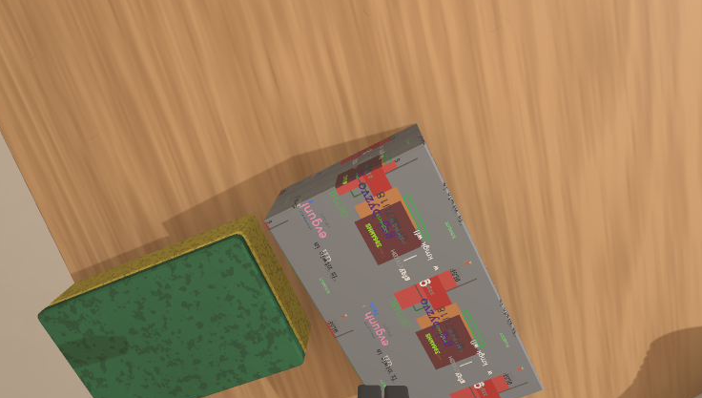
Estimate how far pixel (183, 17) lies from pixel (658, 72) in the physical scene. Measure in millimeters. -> 199 millimeters
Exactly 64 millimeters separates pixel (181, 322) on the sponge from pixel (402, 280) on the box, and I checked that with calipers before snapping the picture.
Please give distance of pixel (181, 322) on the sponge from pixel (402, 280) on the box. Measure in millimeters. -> 64 millimeters
